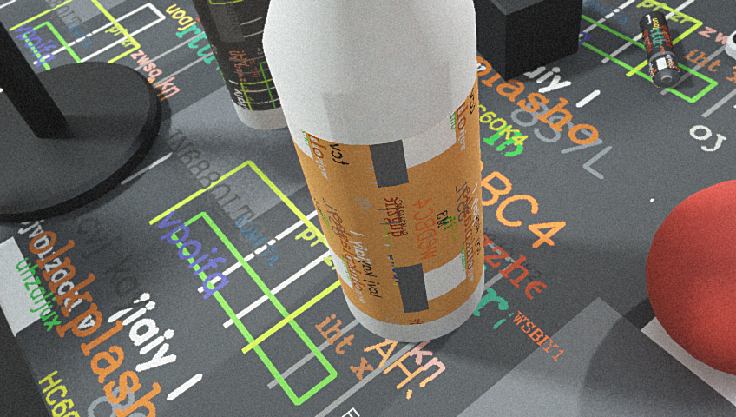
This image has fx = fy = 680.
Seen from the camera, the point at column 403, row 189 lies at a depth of 216 millimeters.
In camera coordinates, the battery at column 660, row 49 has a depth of 365 millimeters.
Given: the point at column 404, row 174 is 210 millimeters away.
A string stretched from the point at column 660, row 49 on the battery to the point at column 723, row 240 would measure 170 millimeters.
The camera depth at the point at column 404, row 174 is 210 millimeters.
